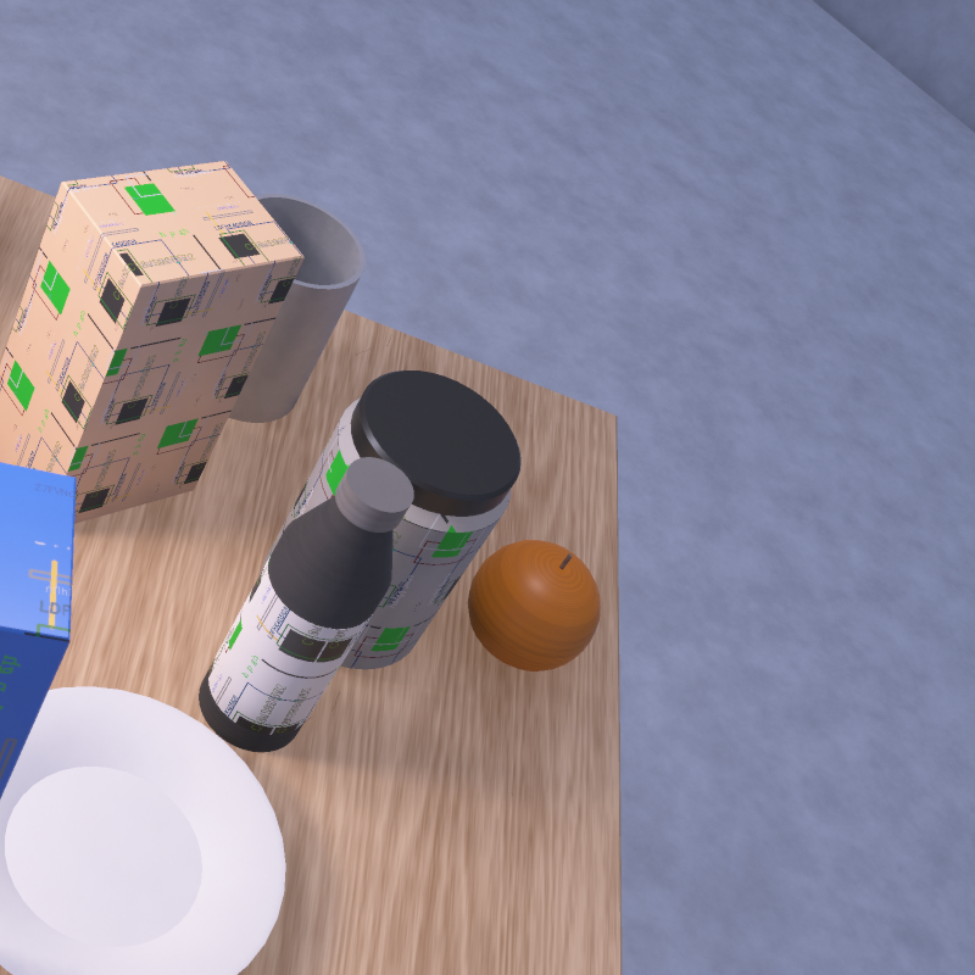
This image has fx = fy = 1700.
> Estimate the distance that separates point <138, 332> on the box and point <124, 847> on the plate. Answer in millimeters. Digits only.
223
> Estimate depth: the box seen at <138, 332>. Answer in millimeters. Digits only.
746
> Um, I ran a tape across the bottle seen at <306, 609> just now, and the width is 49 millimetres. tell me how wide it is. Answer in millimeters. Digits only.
49
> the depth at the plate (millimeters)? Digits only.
714
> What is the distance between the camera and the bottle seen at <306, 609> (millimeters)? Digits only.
709
